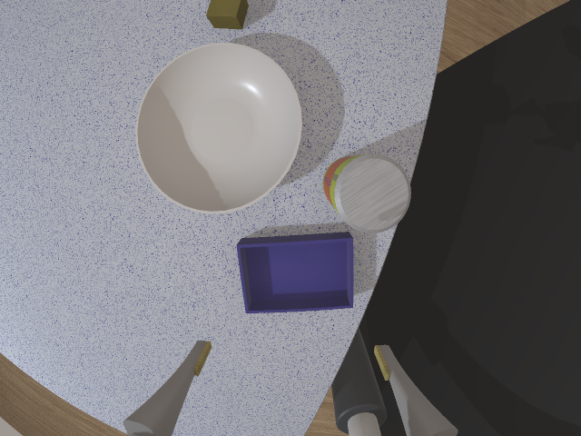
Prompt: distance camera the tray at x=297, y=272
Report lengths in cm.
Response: 36.4 centimetres

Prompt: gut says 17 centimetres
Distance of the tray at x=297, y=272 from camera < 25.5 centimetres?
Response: no

